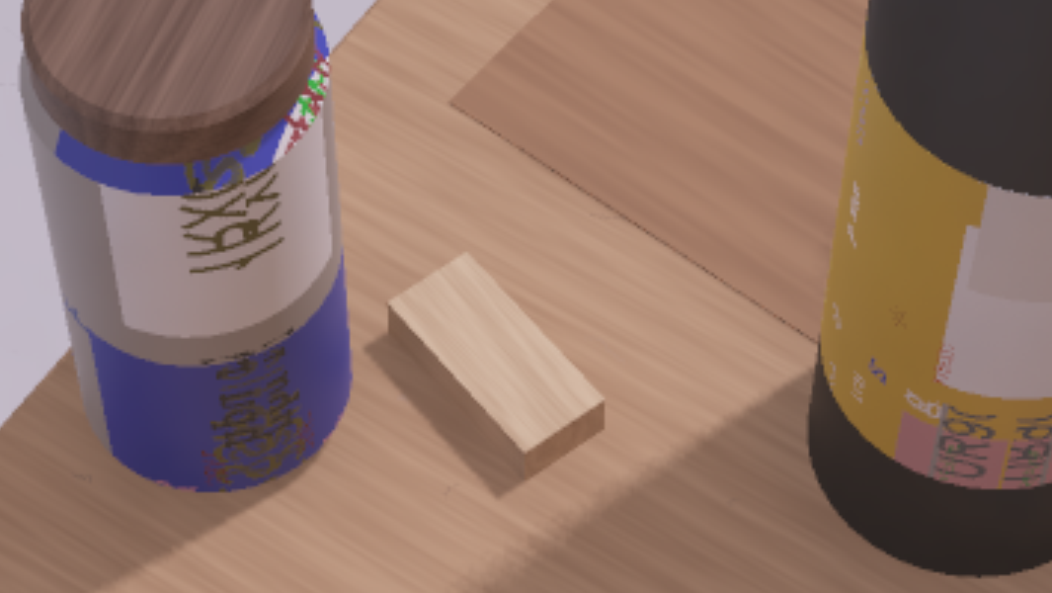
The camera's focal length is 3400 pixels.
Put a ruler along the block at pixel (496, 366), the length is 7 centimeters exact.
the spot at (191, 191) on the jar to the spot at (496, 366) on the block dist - 16 centimeters
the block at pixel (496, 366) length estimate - 7 centimeters
